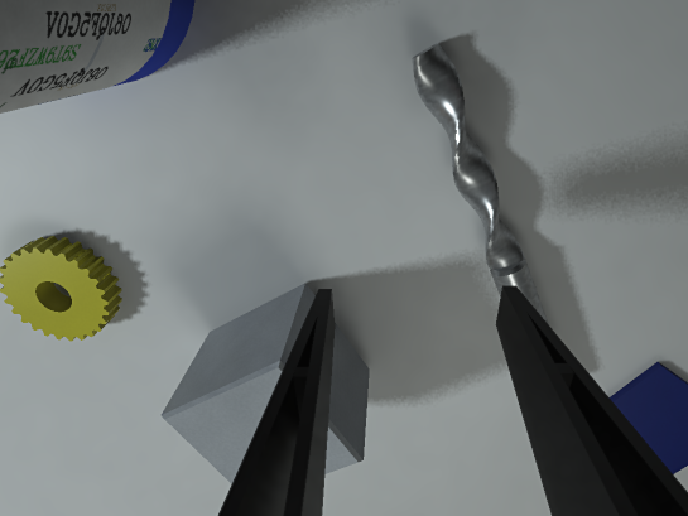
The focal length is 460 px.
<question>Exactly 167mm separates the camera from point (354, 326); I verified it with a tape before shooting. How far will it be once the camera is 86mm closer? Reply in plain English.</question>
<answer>That would be 81mm.</answer>
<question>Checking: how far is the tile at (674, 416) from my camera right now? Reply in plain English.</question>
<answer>169mm.</answer>
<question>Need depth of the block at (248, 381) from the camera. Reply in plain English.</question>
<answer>It's 126mm away.</answer>
